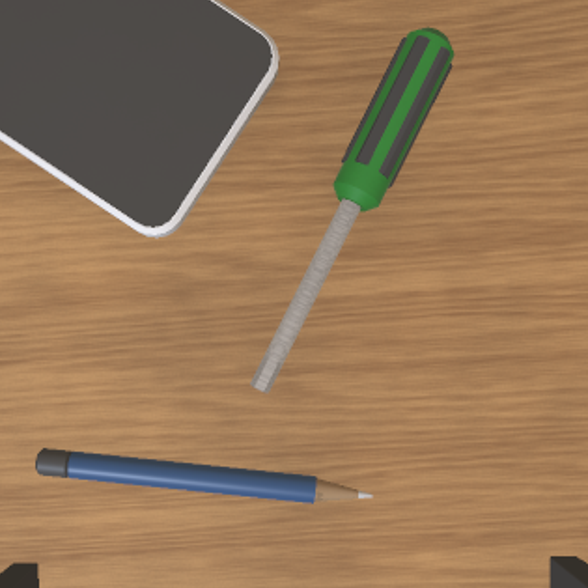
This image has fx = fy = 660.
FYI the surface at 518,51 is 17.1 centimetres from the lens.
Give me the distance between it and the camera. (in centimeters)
According to the information above, 17.1 centimetres.
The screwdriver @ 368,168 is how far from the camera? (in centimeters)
It's 15.5 centimetres away.
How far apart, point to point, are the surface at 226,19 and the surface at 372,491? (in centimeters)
It comes to 11.8 centimetres.
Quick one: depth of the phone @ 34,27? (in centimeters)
It's 16.1 centimetres away.
